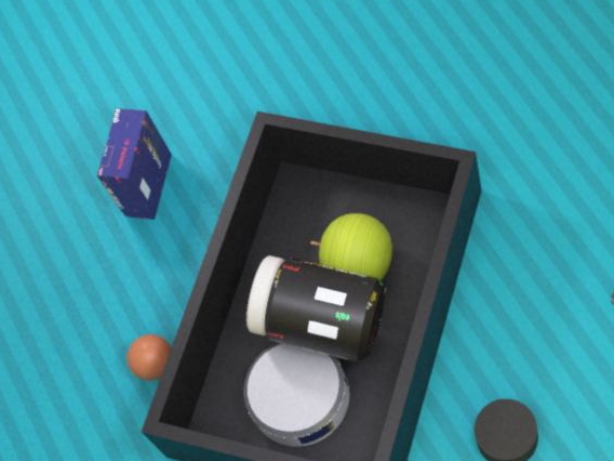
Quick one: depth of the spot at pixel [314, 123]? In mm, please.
Roughly 1201 mm.

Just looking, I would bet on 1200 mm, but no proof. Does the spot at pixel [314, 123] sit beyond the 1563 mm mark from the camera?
No.

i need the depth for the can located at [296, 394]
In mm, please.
Estimated at 1138 mm.

